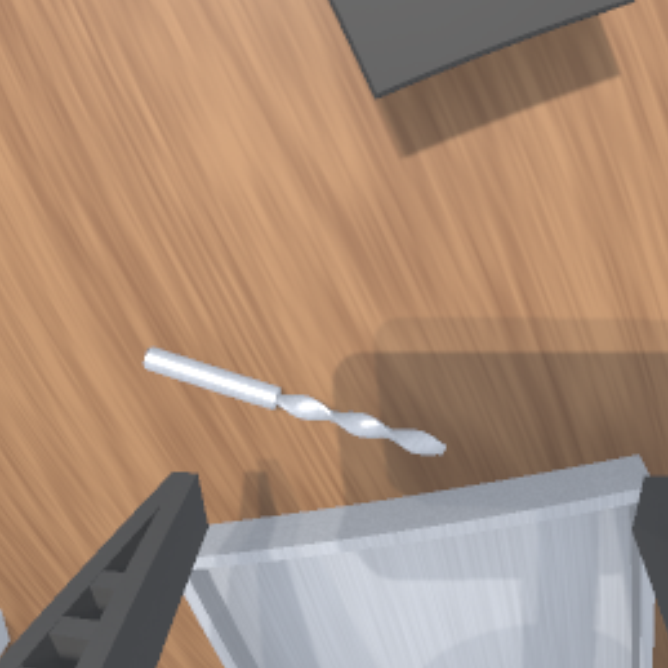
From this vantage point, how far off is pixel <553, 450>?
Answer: It's 142 millimetres away.
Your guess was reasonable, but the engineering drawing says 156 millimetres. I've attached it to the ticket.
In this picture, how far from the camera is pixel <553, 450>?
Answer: It's 156 millimetres, as stated.
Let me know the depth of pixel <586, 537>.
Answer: The depth is 161 millimetres.
